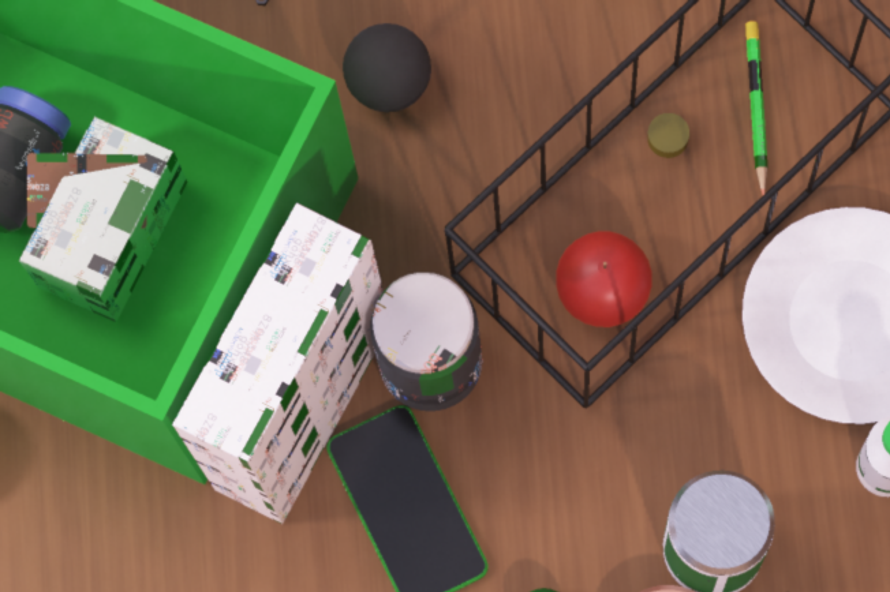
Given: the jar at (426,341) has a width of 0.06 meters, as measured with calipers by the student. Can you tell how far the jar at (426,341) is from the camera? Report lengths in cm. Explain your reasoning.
Actual span ≈ 6.0 cm, as given
Edges: (375, 354), (478, 328)
Span in pixels = √((478 - 375)² + (354 - 328)²) = 106 px
Focal length ≈ 2700 px
Distance from the camera = focal length × actual span / span in pixels = 2700 × 6.0 / 106 = 152.8 cm
